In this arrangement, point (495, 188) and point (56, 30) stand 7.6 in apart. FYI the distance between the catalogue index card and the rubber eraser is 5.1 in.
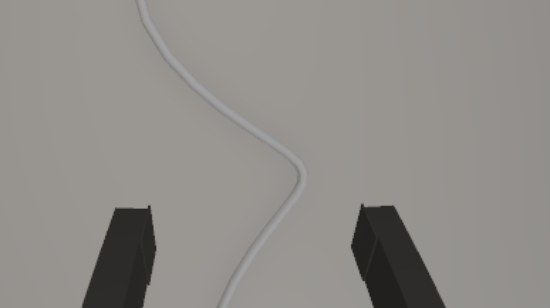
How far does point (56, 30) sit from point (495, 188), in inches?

7.6 in

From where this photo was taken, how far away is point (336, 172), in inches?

about 5.8 in

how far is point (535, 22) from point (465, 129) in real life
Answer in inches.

about 3 in

